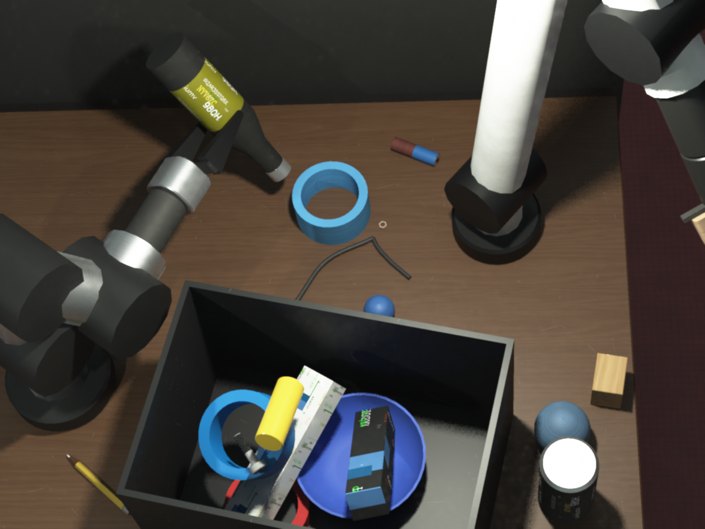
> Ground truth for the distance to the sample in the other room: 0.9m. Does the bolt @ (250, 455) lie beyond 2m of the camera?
No.
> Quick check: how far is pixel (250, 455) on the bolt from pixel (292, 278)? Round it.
Approx. 0.3m.
